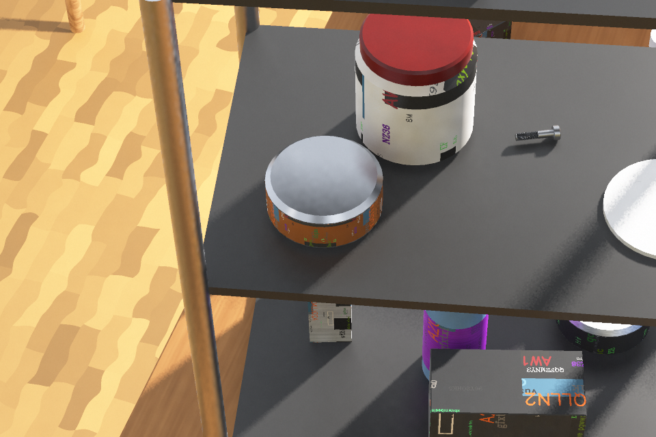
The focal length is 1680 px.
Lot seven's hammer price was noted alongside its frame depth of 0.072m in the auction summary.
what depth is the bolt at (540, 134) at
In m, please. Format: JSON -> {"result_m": 1.26}
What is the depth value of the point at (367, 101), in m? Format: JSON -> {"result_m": 1.22}
